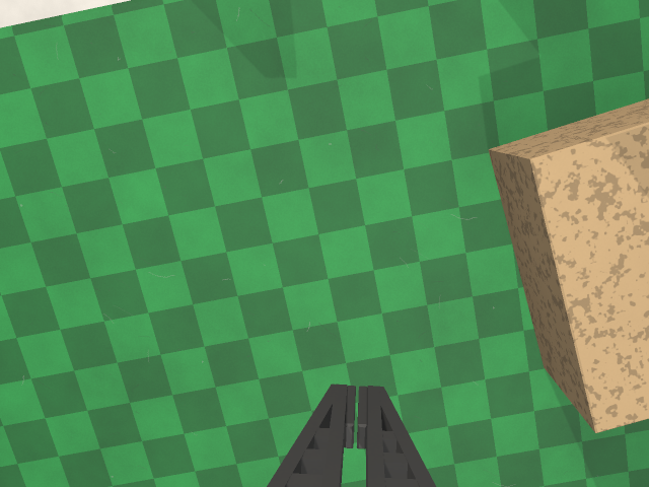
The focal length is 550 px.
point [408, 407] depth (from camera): 0.336 meters
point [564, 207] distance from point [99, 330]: 0.266 meters
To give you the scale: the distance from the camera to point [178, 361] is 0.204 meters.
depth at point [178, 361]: 0.204 meters
